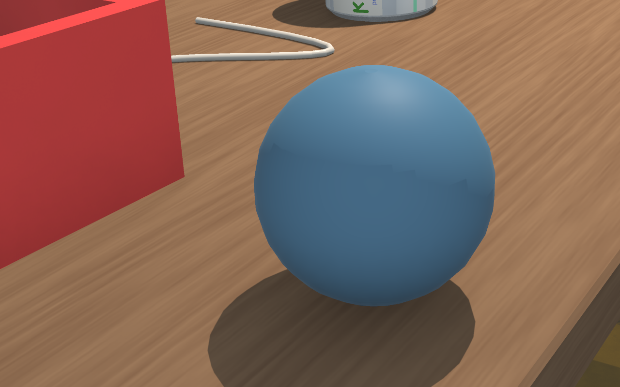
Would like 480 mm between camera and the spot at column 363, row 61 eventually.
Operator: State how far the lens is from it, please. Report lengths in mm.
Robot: 535 mm.
